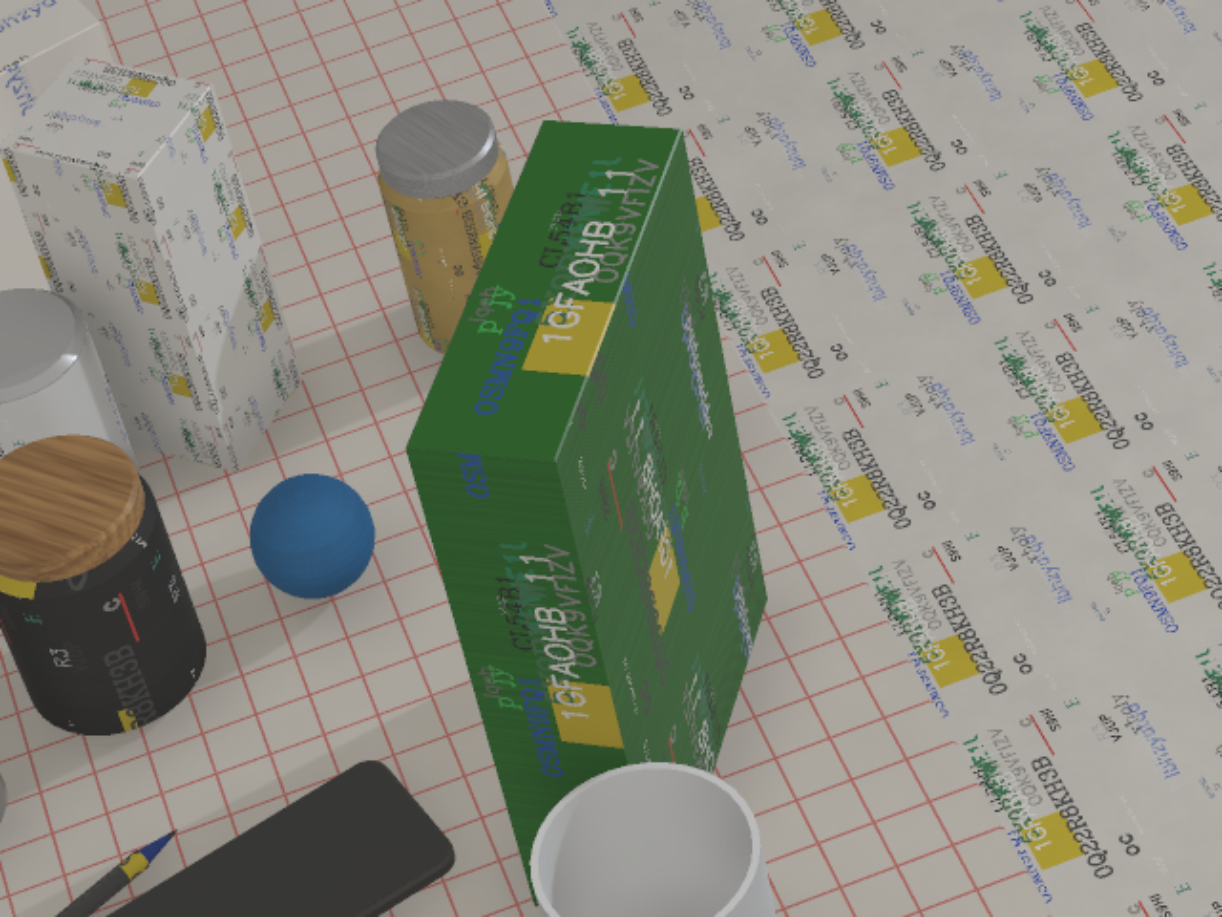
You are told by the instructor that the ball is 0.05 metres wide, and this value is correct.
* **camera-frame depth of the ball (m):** 1.39
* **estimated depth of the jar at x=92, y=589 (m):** 1.33
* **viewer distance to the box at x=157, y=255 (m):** 1.4
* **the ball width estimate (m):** 0.05
